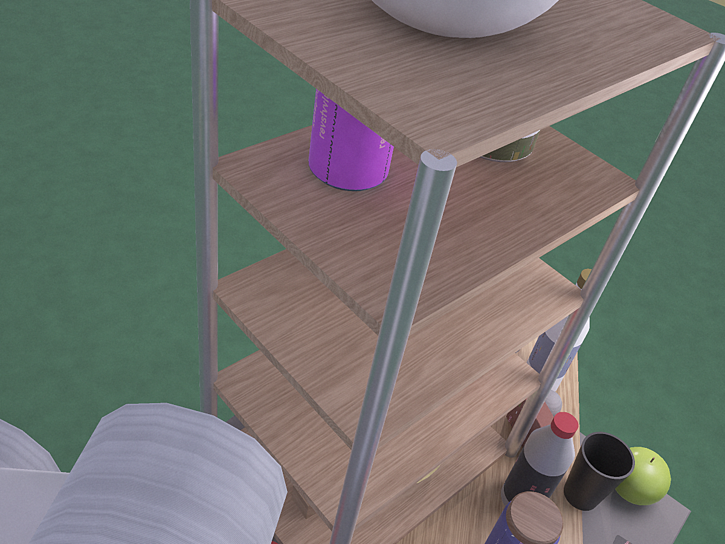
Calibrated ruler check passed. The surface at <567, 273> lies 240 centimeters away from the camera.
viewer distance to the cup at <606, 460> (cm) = 93.8
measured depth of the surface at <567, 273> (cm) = 240
